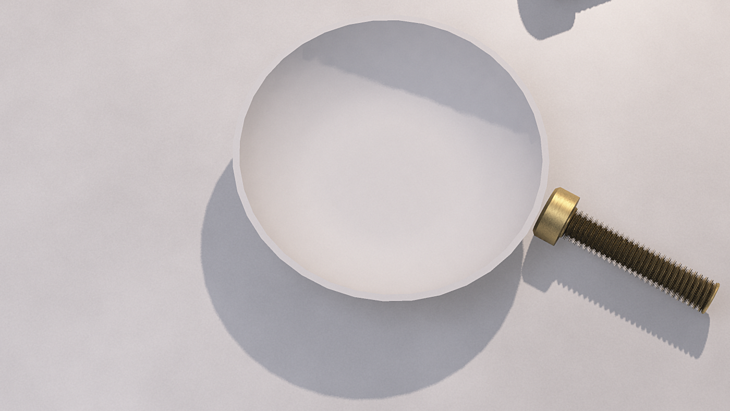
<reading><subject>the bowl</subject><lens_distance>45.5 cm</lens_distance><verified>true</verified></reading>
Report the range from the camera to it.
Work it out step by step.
Distance from the camera: about 45.5 cm (your figure)
So the depth is 45.5 cm.
